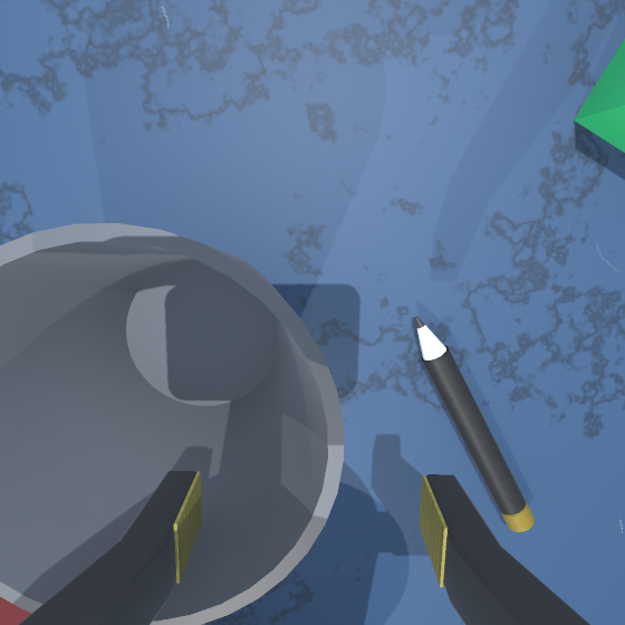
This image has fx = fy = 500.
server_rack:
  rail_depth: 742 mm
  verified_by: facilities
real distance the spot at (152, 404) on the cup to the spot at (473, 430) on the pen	111 mm.
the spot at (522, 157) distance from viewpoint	164 mm.
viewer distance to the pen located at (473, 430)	174 mm.
